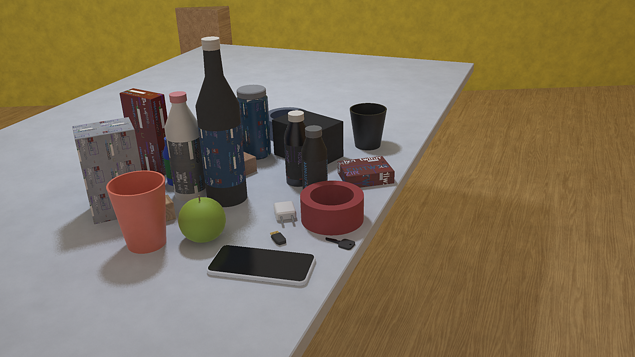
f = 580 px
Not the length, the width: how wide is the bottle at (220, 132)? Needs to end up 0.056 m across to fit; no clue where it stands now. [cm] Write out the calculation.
Depth ~ 100.1 cm
Opposite edges: (198, 124), (239, 119)
Apparent size = sqrt((239 - 198)**2 + (124 - 119)**2) = 41 px
Actual size = depth * apparent size / focal length = 100.1 * 41 / 580 = 7.1 cm
